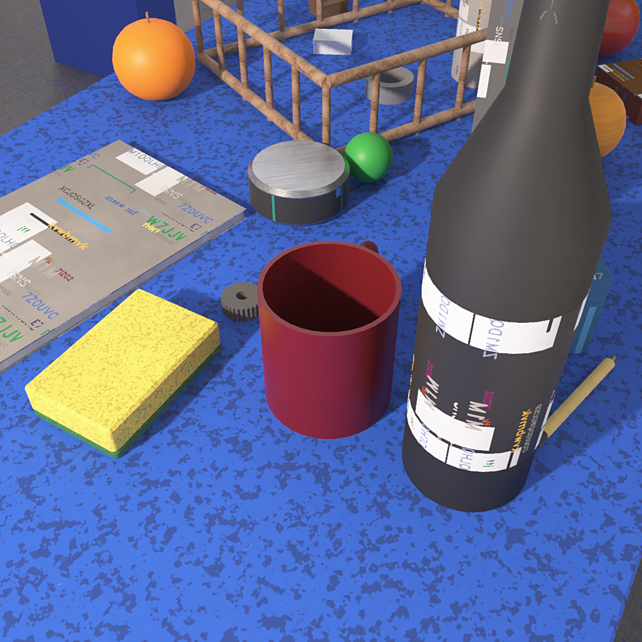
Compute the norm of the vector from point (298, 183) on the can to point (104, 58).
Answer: That's roughly 2.17 m.
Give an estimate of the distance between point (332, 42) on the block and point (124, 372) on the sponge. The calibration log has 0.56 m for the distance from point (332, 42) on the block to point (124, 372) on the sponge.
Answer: It's 0.56 m.
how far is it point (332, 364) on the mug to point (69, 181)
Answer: It comes to 0.377 m.
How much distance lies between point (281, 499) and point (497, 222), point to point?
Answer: It comes to 0.231 m.
